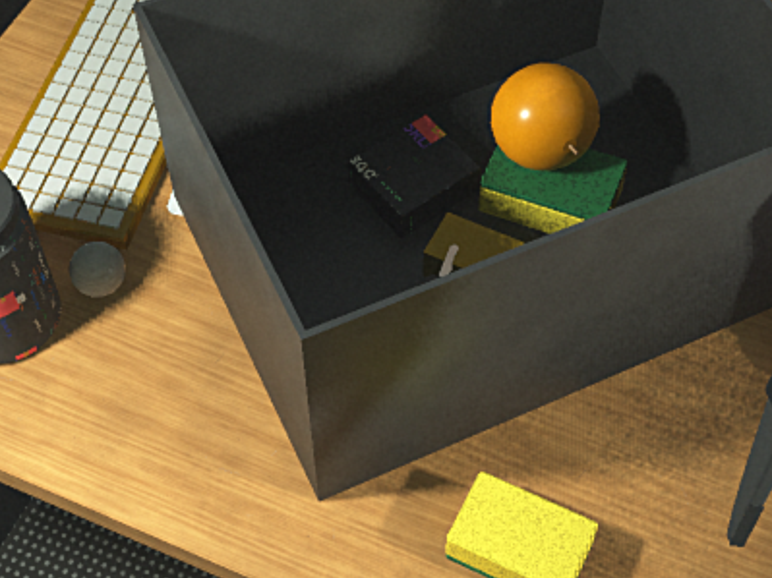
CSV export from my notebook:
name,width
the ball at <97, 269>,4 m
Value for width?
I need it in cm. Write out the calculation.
4 m can't be right, so I'll go by the picture.
Distance ~ 105.9 cm
Endpoints: (70, 269), (124, 269)
Apparent size = 124 - 70 = 54 px
Focal length ~ 1390 px
True size = distance * apparent size / focal length = 105.9 * 54 / 1390 = 4.1 cm
